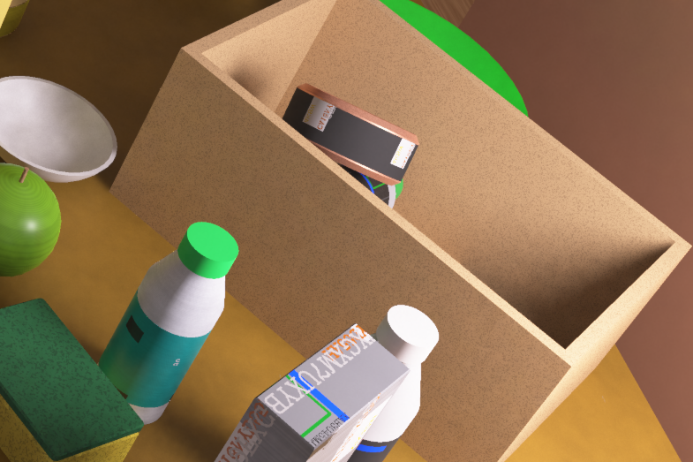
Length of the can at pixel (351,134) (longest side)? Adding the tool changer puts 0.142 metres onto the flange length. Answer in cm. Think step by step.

Distance ≈ 114.7 cm
Edges: (287, 106), (409, 163)
Size in pixels = √((409 − 287)² + (163 − 106)²) = 135 px
Focal length ≈ 1850 px
Real size = distance × size in pixels / focal length = 114.7 × 135 / 1850 = 8.4 cm
